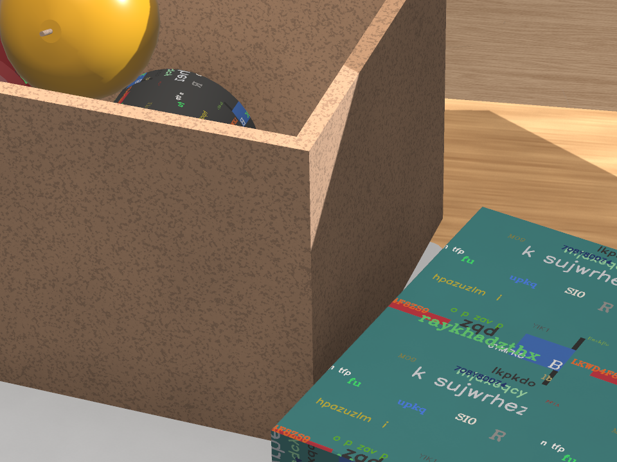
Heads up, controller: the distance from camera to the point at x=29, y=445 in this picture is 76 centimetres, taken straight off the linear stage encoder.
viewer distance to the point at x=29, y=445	76 centimetres
